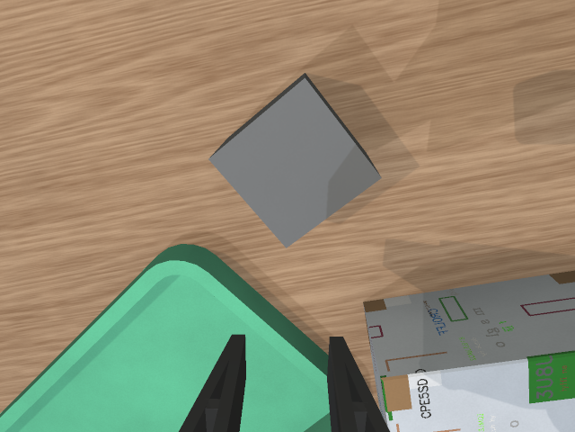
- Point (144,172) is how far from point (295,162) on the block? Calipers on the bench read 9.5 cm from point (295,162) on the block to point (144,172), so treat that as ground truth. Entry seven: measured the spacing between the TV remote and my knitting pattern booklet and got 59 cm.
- 9.5 cm
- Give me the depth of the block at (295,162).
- approx. 18.2 cm
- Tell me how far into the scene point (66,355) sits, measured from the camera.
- approx. 25.2 cm
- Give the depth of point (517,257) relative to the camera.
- approx. 24.5 cm
